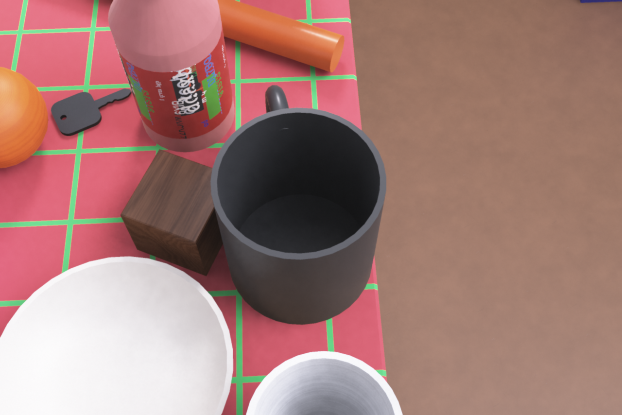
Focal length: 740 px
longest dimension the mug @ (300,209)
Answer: 116 mm
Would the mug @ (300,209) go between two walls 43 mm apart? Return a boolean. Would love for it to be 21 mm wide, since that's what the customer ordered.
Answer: false
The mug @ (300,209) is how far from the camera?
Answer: 433 mm
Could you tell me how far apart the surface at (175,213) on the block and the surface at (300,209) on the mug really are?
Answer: 80 mm
